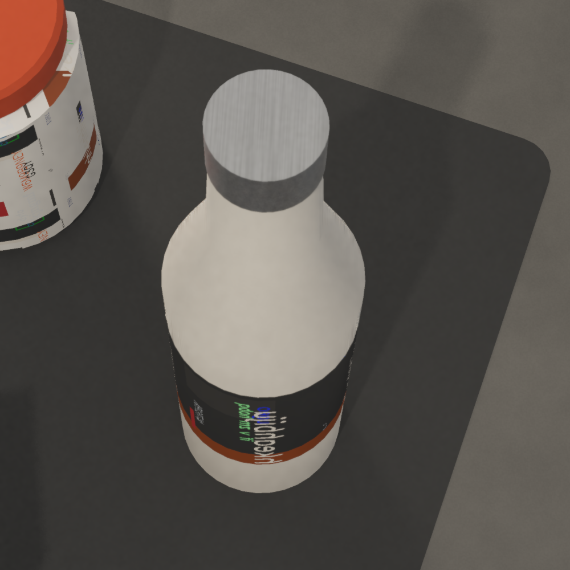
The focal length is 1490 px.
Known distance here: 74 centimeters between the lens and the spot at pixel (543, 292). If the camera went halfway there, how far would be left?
That would be 37 centimeters.
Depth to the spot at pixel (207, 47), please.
The distance from the camera to the spot at pixel (207, 47) is 79 centimeters.
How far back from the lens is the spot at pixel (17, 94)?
The distance between the lens and the spot at pixel (17, 94) is 62 centimeters.
